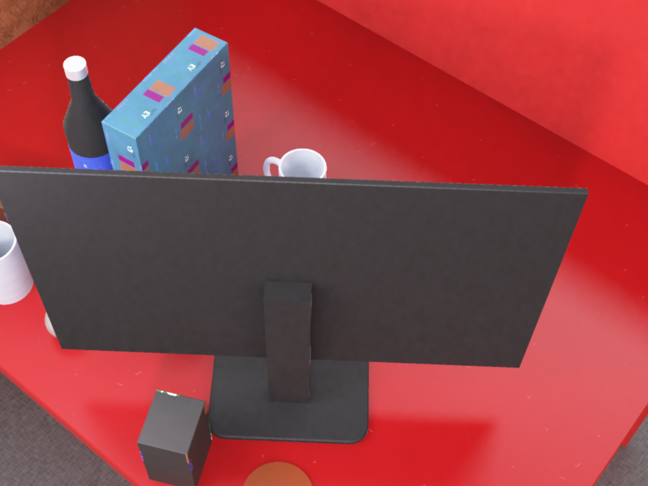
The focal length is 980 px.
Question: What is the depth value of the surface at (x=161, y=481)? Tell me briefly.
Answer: The surface at (x=161, y=481) sits 1.286m from the camera.

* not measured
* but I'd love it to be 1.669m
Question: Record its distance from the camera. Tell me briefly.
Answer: Seen from the camera, the surface at (x=161, y=481) lies at a depth of 1.286m.

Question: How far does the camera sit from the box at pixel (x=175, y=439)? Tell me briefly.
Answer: The box at pixel (x=175, y=439) sits 1.193m from the camera.

